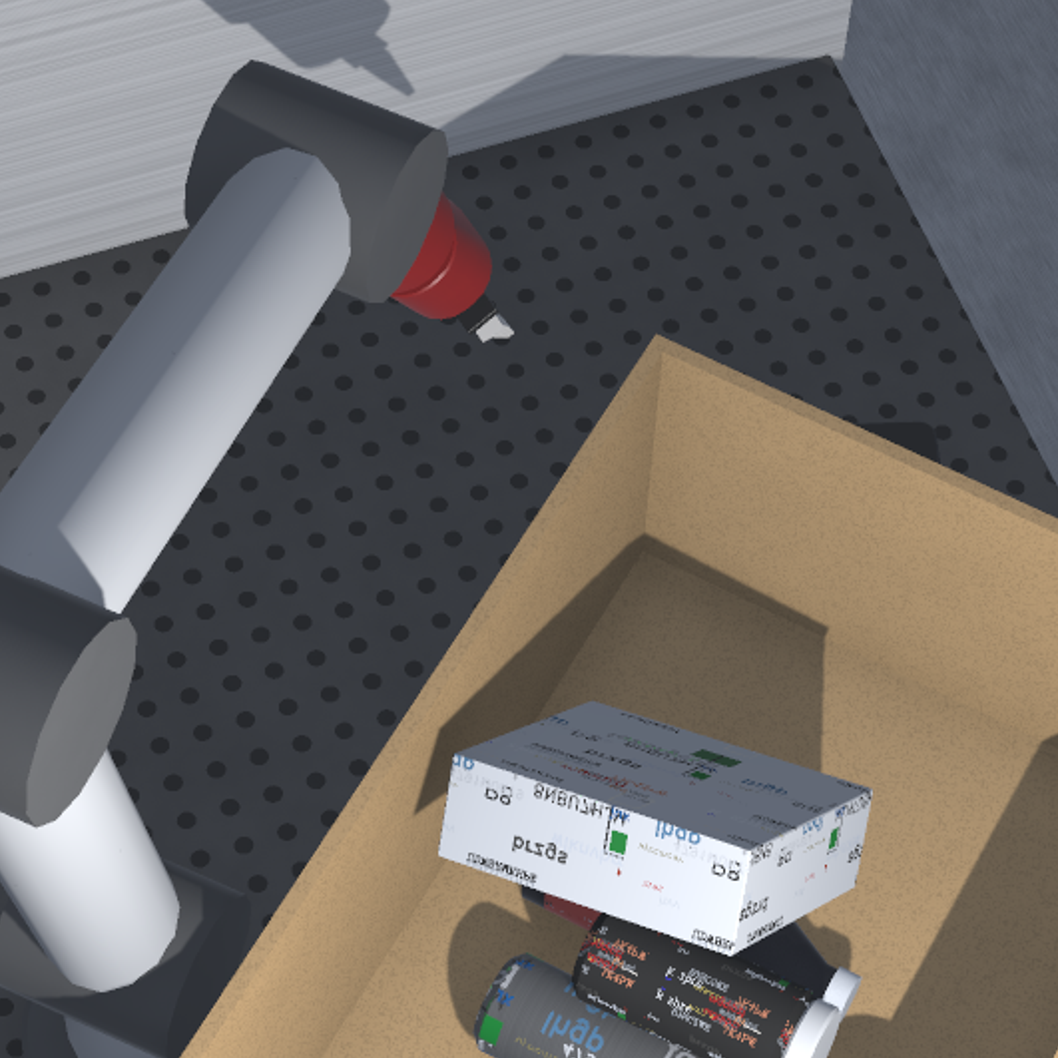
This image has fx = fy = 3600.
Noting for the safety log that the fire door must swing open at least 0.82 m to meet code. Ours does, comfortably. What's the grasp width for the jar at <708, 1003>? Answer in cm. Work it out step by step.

Distance ≈ 198.8 cm
Opposite edges: (682, 1047), (726, 955)
Span in the image = √((726 - 682)² + (1047 - 955)²) = 102 px
Actual span = distance · span in the image / focal length = 198.8 · 102 / 3600 = 5.6 cm
